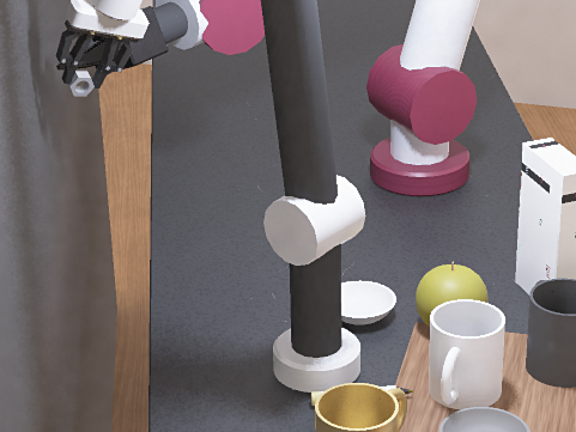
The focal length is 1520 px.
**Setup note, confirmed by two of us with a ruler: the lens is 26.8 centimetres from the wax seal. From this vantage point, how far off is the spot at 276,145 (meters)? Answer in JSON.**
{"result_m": 2.17}

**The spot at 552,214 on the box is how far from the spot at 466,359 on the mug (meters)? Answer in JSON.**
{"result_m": 0.23}

